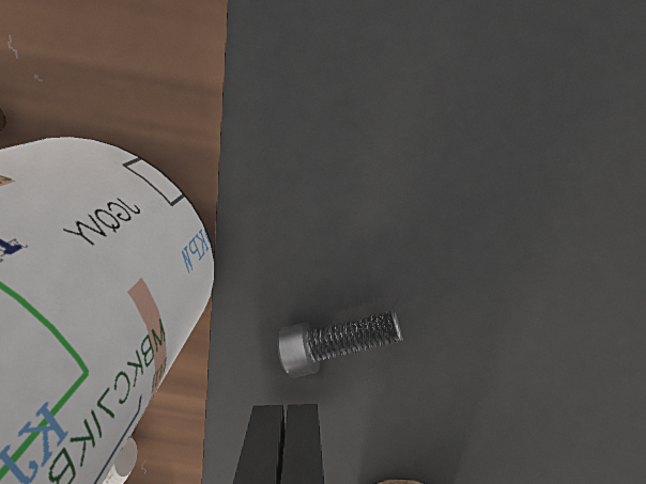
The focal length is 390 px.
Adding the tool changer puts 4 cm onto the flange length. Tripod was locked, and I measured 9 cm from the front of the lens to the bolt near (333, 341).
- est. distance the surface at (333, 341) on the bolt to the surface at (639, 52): 8 cm
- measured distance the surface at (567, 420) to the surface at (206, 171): 12 cm
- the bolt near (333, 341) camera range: 9 cm
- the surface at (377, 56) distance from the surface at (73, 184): 6 cm
